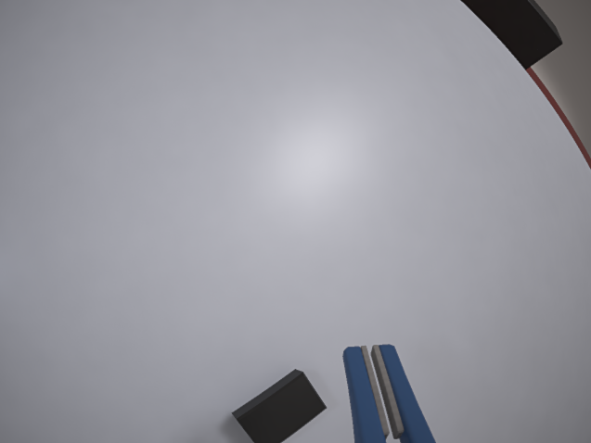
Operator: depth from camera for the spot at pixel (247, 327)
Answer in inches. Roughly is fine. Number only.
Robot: 7
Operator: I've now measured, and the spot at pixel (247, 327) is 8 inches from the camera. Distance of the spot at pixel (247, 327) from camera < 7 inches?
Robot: no
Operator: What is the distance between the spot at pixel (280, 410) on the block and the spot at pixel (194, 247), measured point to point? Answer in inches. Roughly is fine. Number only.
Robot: 5
